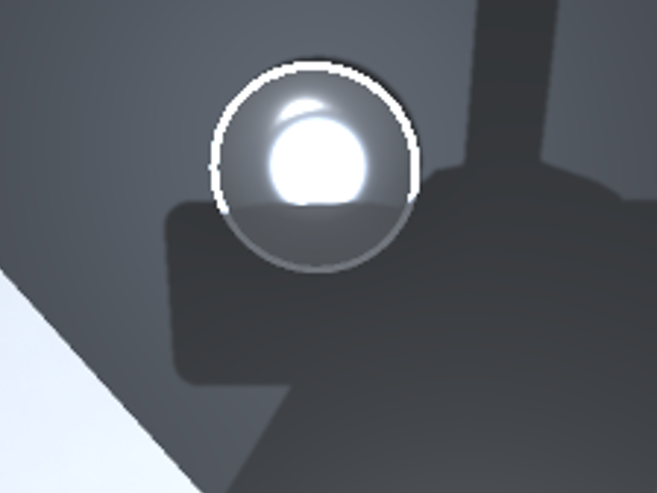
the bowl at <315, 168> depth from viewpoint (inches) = 17
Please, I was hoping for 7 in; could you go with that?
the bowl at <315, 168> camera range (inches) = 17
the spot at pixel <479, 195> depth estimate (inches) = 17
